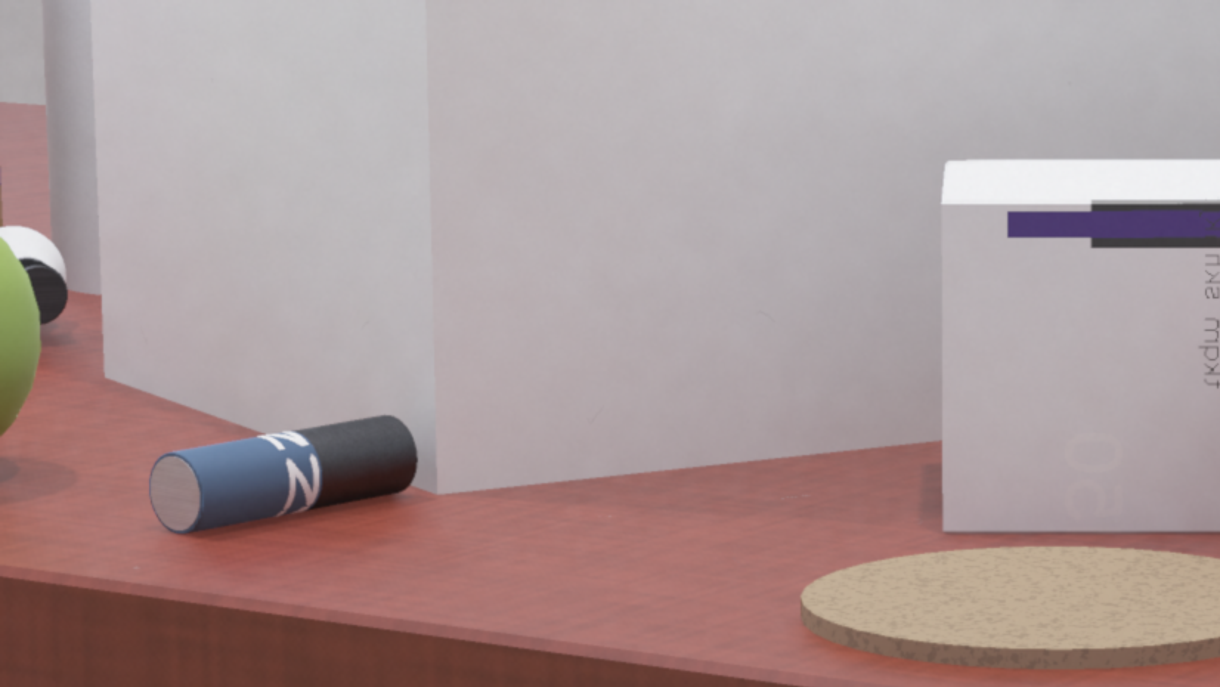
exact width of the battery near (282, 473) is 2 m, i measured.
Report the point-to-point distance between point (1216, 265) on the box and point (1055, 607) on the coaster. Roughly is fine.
About 12 cm
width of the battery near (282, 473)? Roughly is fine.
Roughly 2 cm. The 2 m figure must have the wrong number or unit.
